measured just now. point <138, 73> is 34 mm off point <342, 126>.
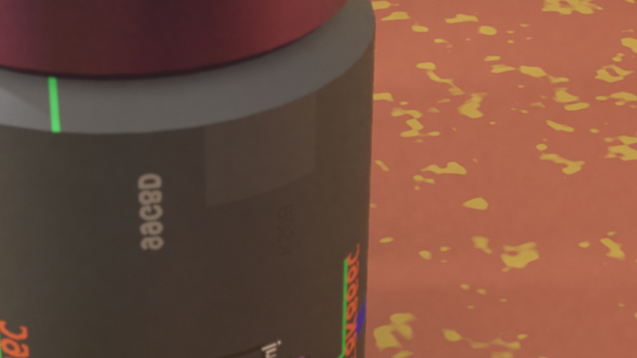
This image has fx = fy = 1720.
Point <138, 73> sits 219 mm from the camera.
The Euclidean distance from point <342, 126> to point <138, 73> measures 34 mm.
